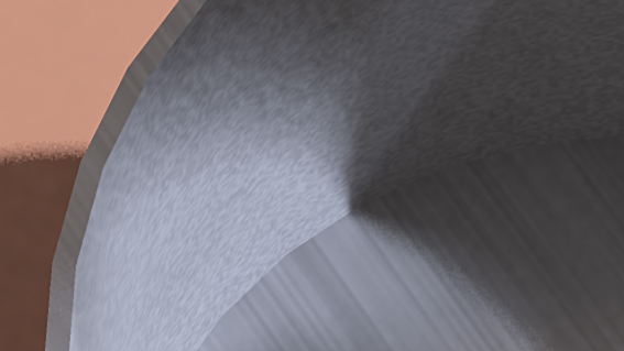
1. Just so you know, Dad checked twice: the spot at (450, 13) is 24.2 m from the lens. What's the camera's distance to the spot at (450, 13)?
About 24.2 inches, going by the photo. Is 24.2 m a typo?
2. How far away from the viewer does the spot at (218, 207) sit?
About 24.1 inches from the camera.
